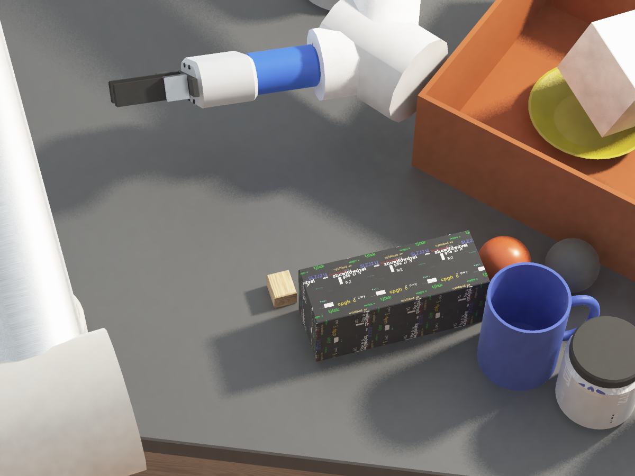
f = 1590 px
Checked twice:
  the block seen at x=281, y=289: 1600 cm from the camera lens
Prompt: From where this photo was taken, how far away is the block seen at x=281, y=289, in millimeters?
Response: That 1600 cm doesn't fit this picture. I'd estimate 1634 mm.

